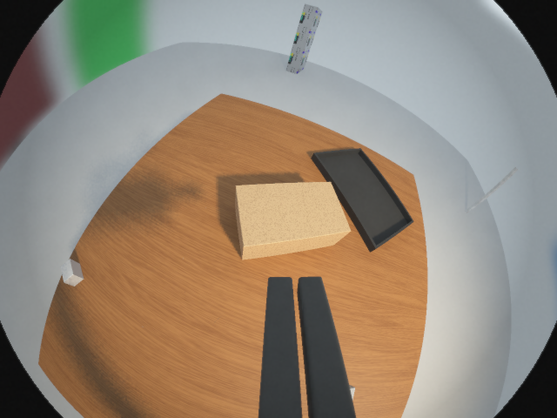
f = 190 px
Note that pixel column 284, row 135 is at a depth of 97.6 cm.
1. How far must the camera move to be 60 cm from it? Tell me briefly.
That would be 37.6 cm.
